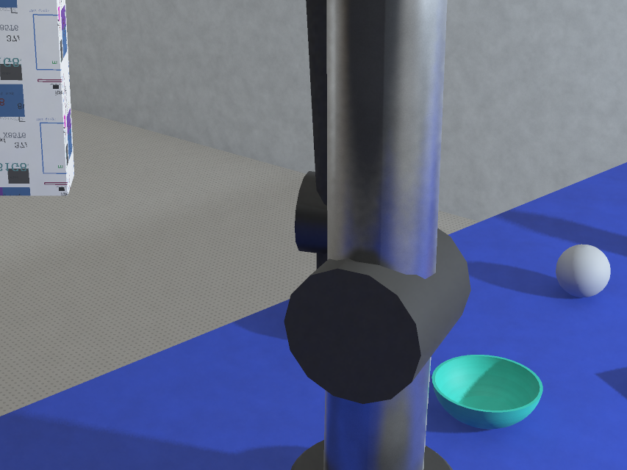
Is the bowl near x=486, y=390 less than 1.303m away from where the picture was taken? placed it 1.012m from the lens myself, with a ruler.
Yes.
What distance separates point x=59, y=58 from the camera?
0.894m.
